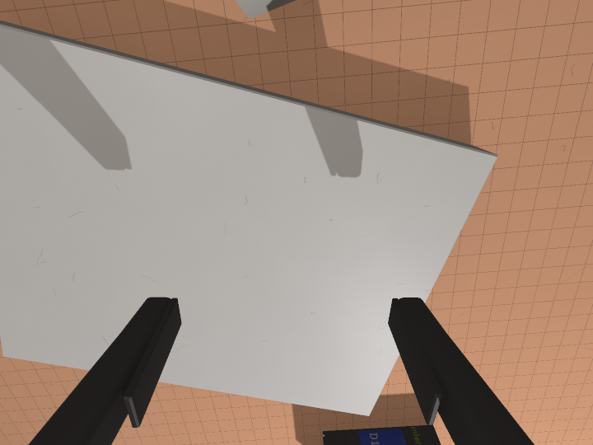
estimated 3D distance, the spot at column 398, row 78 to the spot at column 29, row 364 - 11.2 inches
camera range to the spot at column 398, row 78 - 6 inches
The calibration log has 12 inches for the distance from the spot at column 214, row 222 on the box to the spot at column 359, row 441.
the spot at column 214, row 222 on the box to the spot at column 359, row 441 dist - 12 inches
